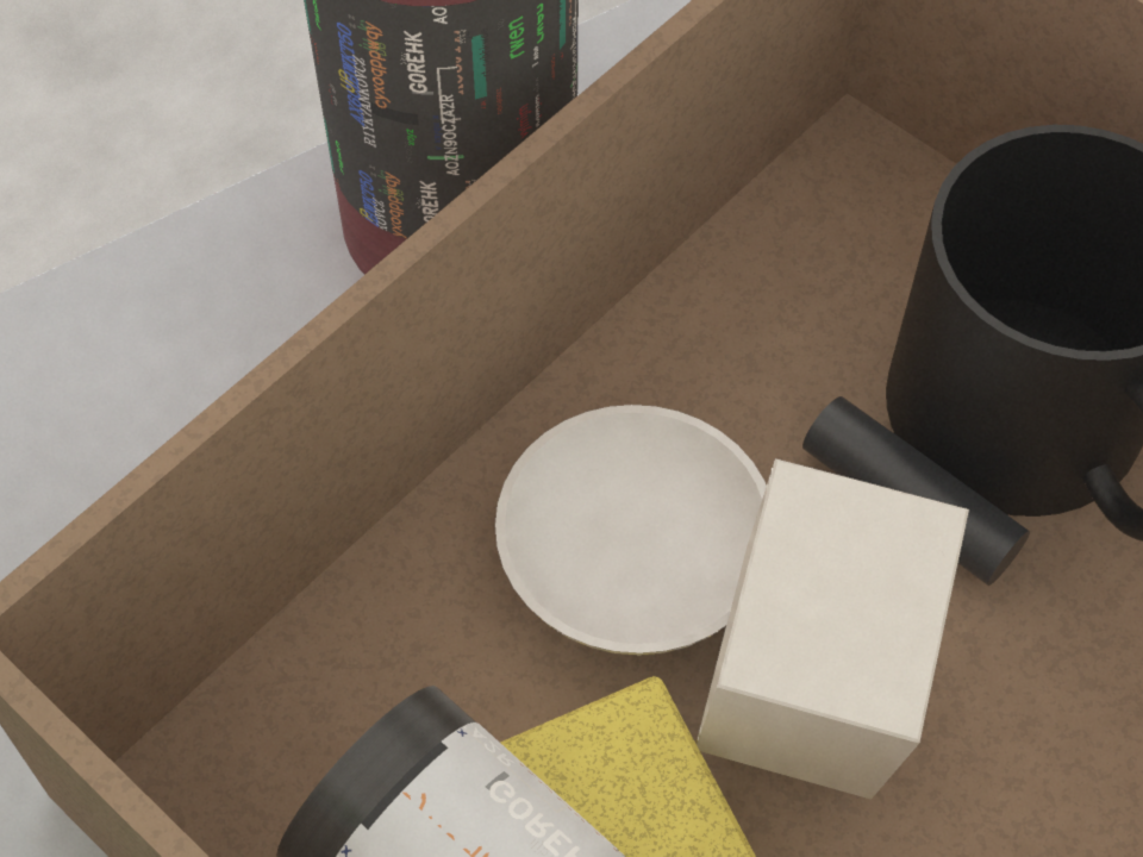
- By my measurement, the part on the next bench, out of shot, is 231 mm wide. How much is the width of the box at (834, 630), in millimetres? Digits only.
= 56
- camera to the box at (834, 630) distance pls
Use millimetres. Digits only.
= 498
